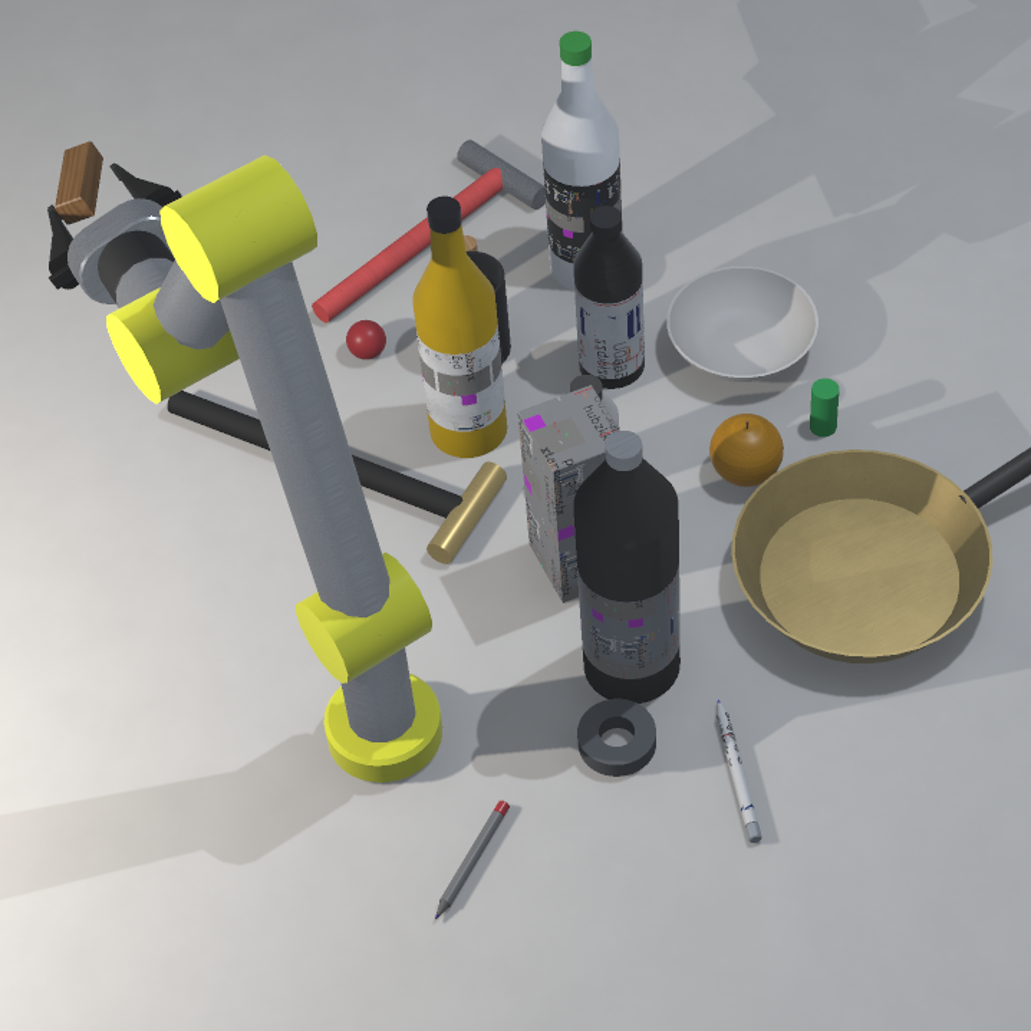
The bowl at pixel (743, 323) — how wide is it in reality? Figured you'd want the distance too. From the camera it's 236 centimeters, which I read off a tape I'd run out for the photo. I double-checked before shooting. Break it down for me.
Distance from the camera = 236.0 cm (as stated)
Edges: (666, 323), (817, 323)
Size in the image = 817 − 666 = 151 px
Focal length ≈ 2470 px
Actual size = distance from the camera × size in the image ÷ focal length = 236.0 × 151 ÷ 2470 = 14.4 cm
